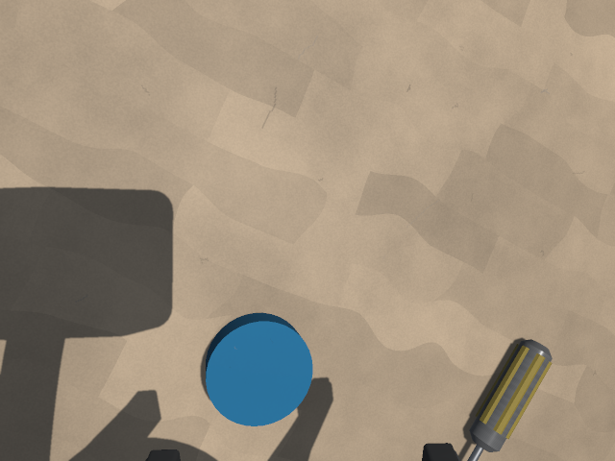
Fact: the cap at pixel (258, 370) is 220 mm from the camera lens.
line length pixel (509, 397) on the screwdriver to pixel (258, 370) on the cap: 160 mm
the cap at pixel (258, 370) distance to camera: 220 mm
